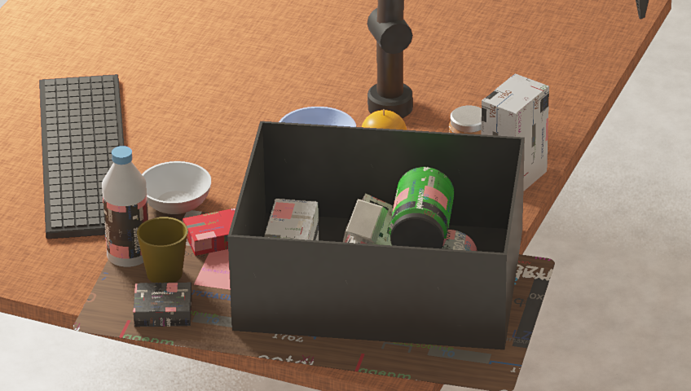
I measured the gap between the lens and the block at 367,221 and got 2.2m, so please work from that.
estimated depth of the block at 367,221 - 2.2m
